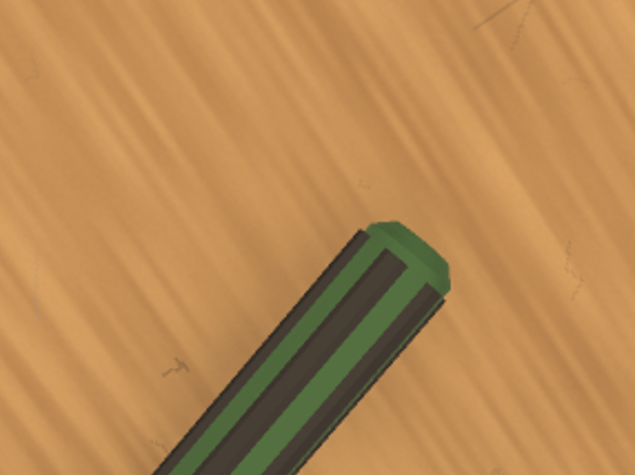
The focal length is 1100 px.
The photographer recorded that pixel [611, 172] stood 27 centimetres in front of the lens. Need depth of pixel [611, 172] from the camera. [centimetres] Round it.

27 centimetres

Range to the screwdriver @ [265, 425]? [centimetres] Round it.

Roughly 24 centimetres

